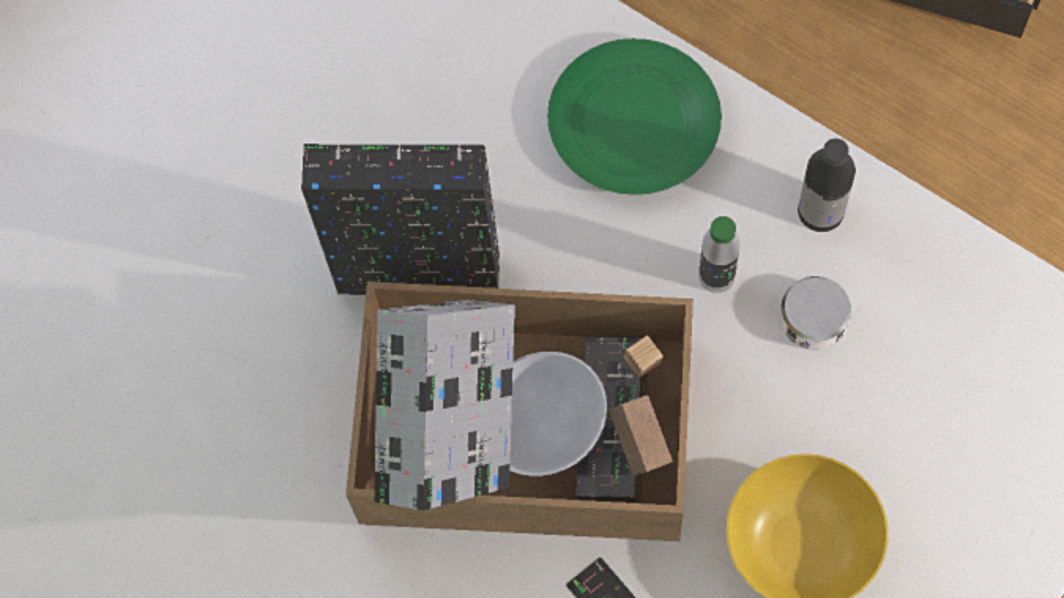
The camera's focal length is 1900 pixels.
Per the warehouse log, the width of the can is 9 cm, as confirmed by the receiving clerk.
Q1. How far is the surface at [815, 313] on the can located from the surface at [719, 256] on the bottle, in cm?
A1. 16

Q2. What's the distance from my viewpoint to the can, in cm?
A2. 247

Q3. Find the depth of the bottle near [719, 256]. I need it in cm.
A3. 241

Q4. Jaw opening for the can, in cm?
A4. 9

